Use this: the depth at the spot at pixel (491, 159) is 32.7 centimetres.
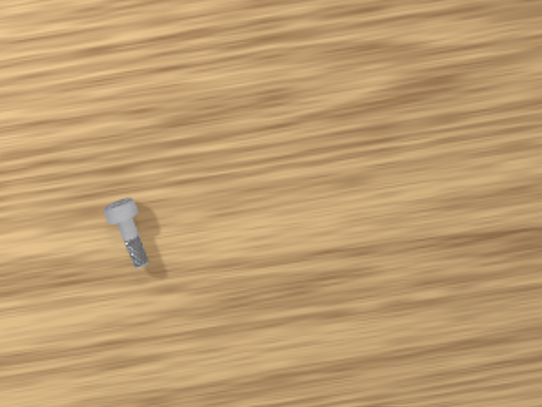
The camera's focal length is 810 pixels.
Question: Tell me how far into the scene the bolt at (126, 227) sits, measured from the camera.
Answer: Roughly 29.4 centimetres

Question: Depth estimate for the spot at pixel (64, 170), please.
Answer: Roughly 29.4 centimetres

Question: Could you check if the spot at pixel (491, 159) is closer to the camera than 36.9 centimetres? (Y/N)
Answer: Y

